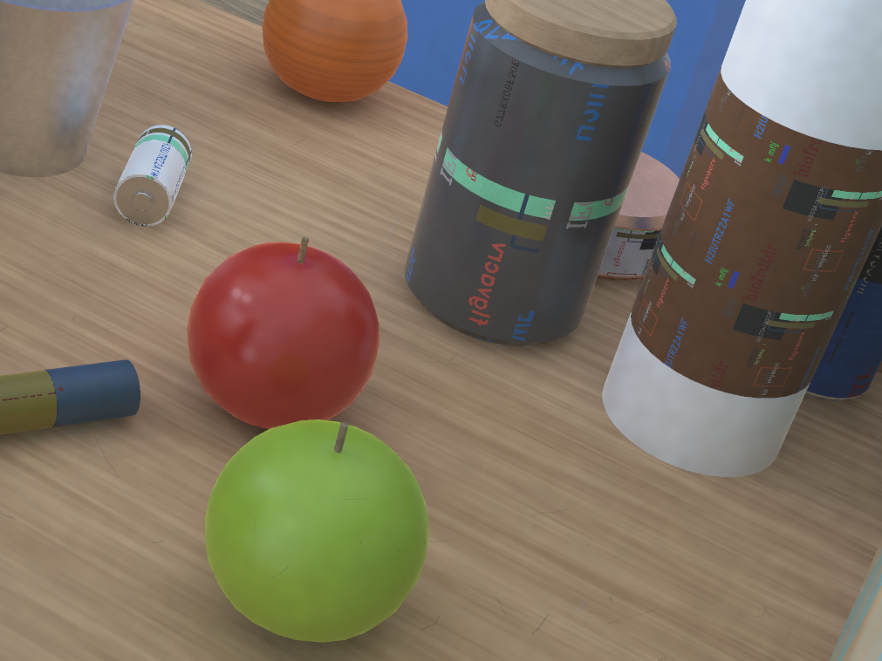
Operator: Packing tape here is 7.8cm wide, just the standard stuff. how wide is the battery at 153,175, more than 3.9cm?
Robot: no
